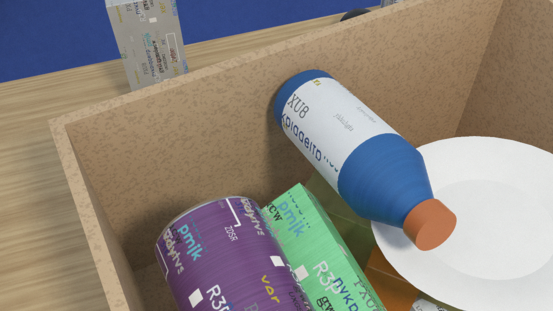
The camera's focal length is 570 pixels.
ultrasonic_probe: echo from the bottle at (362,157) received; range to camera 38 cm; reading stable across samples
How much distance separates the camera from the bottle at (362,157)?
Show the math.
Distance: about 38.0 cm (given)
There's nothing to calculate: the depth is 38.0 cm.
